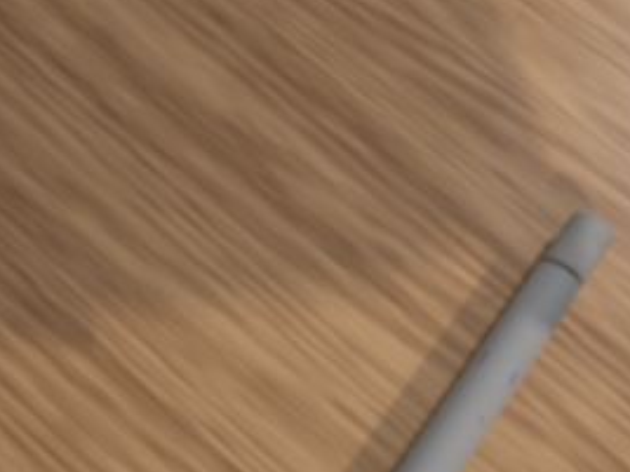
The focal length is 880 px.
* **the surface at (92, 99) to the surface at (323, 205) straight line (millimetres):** 47
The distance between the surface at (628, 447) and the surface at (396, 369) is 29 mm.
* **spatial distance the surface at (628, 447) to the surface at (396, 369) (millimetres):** 29
